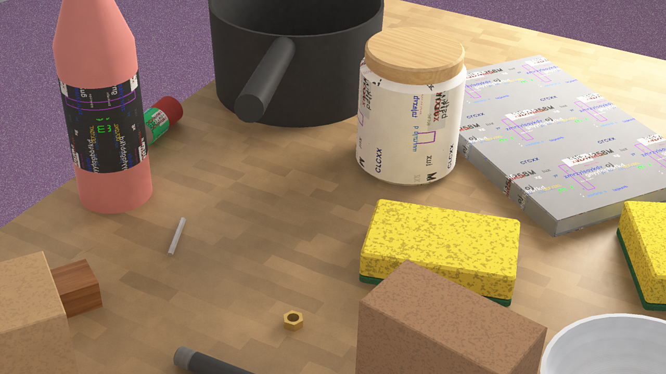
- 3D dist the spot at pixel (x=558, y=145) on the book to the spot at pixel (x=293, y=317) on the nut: 31.3 cm
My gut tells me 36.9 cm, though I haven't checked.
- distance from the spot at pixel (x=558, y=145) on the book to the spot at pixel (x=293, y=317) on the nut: 31.3 cm
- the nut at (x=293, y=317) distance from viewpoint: 59.6 cm
